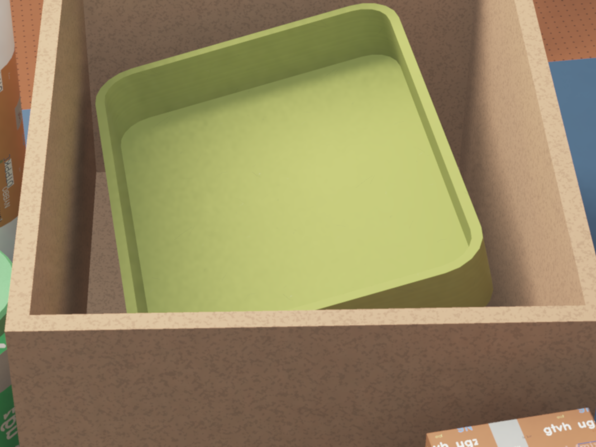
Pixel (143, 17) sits 110.4 cm from the camera.
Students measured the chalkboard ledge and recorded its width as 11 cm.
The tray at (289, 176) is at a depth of 102.2 cm.
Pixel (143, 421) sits 80.2 cm from the camera.
